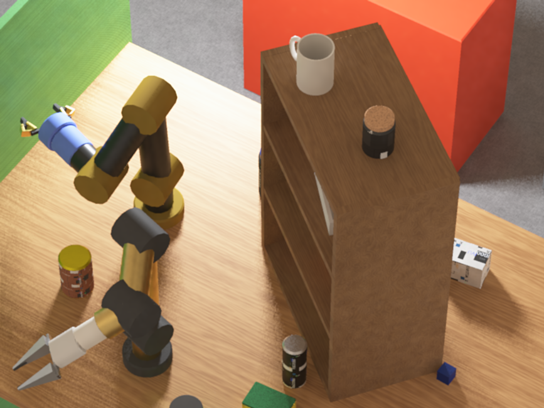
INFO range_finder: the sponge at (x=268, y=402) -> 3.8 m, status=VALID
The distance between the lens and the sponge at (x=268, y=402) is 3.8 m.
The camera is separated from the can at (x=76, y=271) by 3.9 m.
